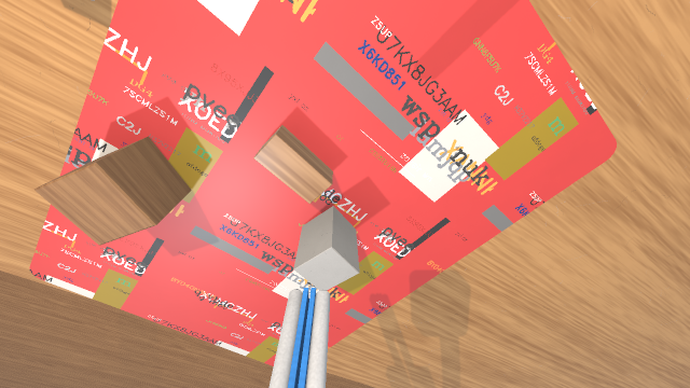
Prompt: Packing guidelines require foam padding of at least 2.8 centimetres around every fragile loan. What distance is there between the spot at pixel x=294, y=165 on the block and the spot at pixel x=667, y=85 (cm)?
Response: Straight line: 25.9 centimetres.

